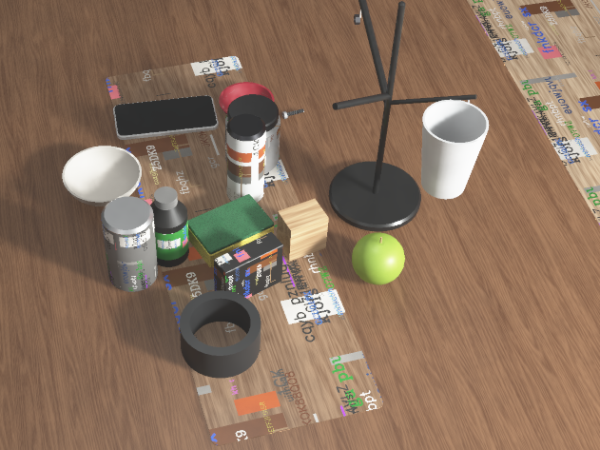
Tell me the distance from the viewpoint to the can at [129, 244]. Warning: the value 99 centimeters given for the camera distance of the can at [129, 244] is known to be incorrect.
139 centimeters
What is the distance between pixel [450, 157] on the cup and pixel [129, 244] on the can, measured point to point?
41 centimeters
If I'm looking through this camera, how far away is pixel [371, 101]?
143 centimeters
